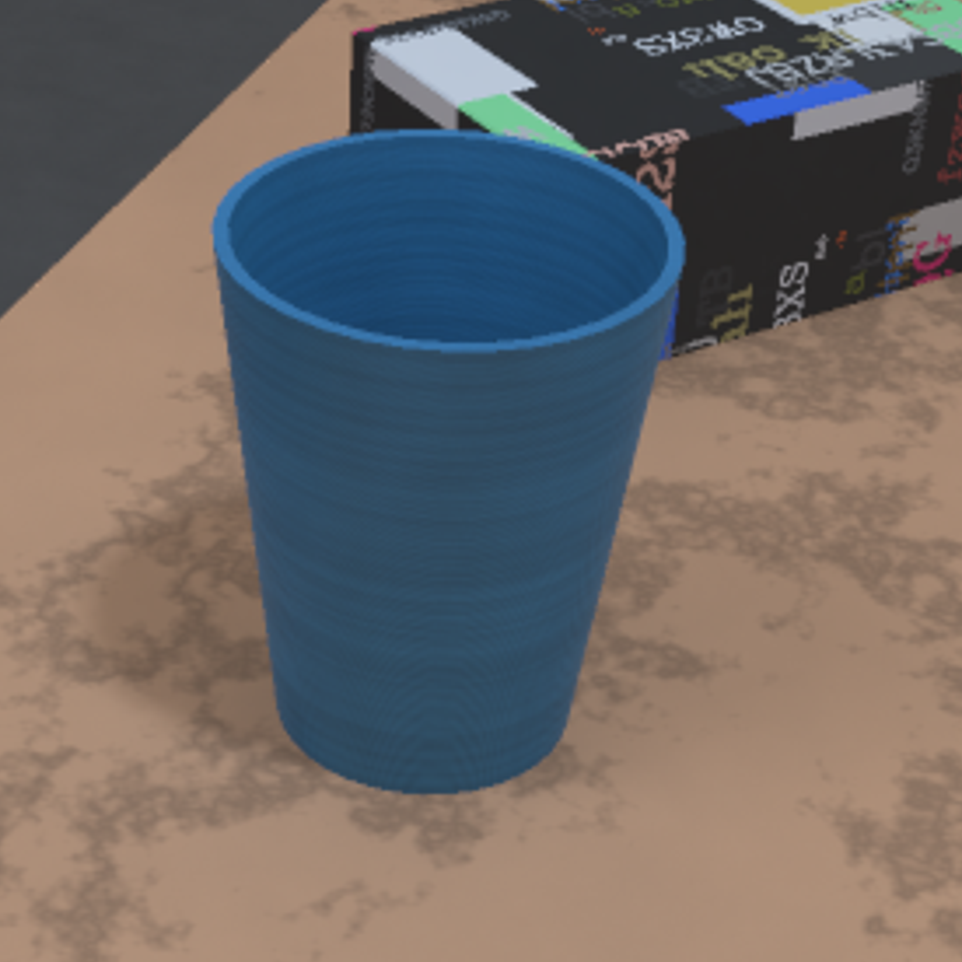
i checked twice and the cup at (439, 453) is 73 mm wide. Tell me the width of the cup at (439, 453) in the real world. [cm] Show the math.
Actual span ~ 7.3 cm, as given
Answer: 7.3 cm
